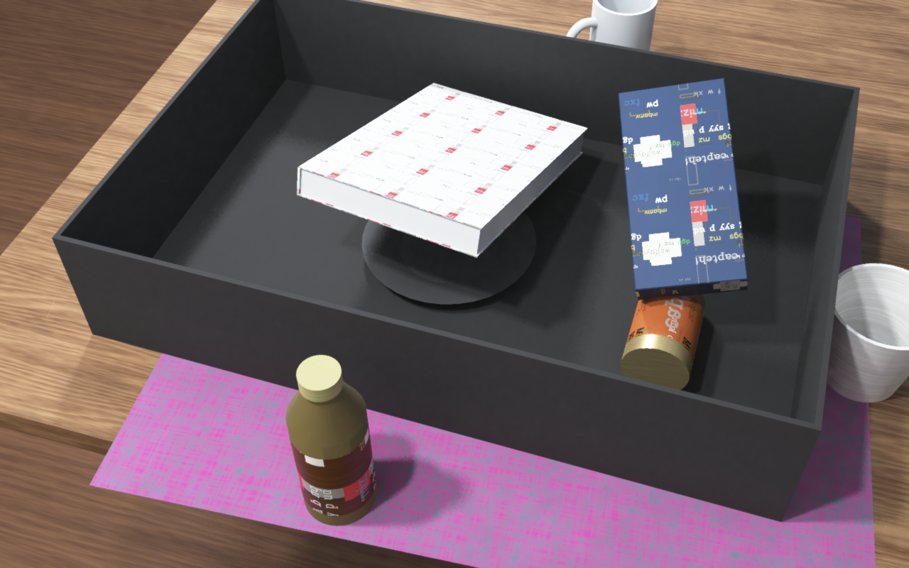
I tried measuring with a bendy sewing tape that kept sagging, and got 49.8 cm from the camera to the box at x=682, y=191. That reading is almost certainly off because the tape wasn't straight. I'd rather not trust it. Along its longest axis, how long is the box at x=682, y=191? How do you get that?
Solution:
Depth ≈ 84.9 cm
Edge pixels: (671, 86), (692, 294)
Size in pixels = √((692 − 671)² + (294 − 86)²) = 209 px
Focal length ≈ 1020 px
Actual size = depth × size in pixels / focal length = 84.9 × 209 / 1020 = 17.4 cm
